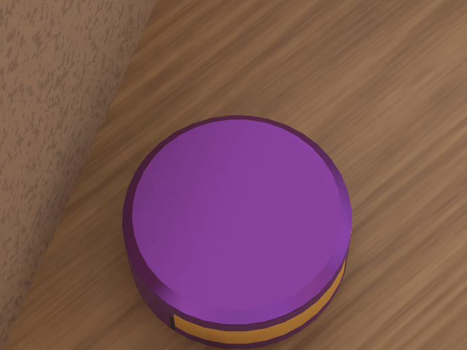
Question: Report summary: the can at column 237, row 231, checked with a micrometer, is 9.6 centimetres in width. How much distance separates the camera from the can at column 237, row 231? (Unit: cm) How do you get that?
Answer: Real size ≈ 9.6 cm (your figure)
Opposite edges: (123, 232), (351, 232)
Size in the image = 351 - 123 = 228 px
Focal length ≈ 1420 px
Distance from the camera = focal length × real size / size in the image = 1420 × 9.6 / 228 = 59.8 cm
